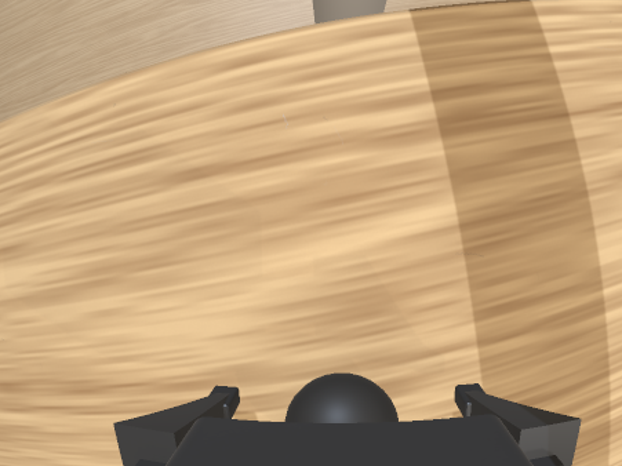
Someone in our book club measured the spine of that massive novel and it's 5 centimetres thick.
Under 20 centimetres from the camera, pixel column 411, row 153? yep
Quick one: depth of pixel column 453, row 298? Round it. ~15 centimetres
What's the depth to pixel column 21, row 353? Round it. ~17 centimetres
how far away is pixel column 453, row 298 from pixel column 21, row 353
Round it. ~20 centimetres
